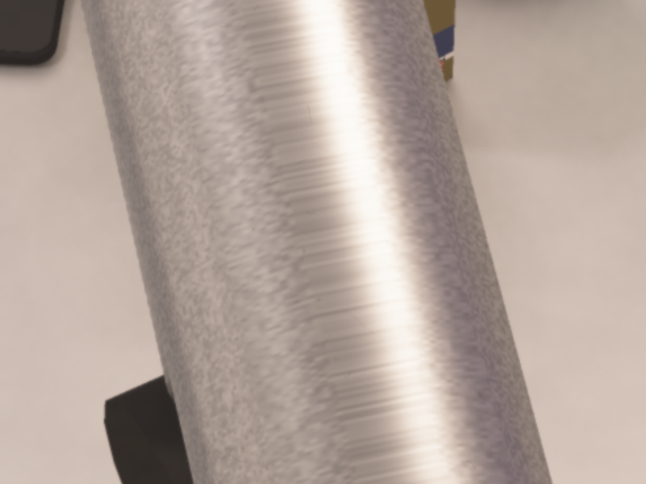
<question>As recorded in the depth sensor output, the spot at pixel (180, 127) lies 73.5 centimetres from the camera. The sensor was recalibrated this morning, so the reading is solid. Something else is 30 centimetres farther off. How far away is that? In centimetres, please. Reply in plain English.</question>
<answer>That comes to 103.5 centimetres.</answer>
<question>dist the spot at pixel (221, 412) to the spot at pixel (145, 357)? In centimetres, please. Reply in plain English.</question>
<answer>81.7 centimetres</answer>
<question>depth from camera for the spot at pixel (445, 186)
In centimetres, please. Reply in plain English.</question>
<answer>73.5 centimetres from the camera.</answer>
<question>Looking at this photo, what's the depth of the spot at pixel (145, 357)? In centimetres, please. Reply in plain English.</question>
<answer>The camera is 153 centimetres from the spot at pixel (145, 357).</answer>
